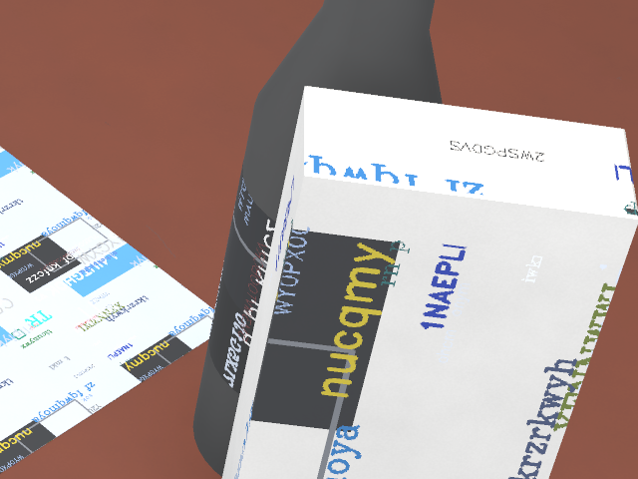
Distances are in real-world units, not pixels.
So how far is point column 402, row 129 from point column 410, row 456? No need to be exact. 11 cm
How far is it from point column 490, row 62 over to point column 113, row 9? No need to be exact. 16 cm
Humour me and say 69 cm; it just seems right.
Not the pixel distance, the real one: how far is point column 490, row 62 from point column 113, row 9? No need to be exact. 16 cm
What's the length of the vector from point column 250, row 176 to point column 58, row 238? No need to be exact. 16 cm
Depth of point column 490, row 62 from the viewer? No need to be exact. 96 cm
